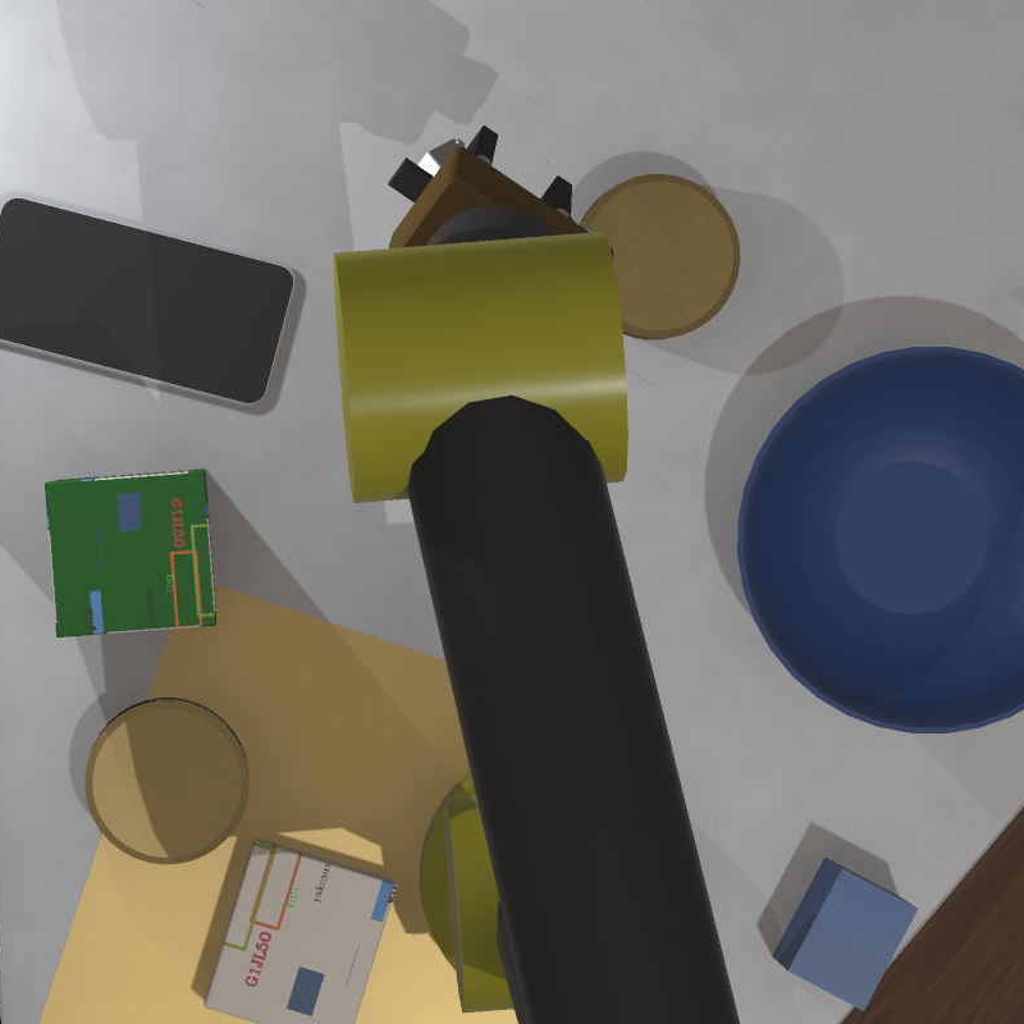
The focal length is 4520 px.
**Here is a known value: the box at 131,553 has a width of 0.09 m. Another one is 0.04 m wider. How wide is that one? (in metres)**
0.13 m.

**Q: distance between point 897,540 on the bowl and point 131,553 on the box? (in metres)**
About 0.52 m.

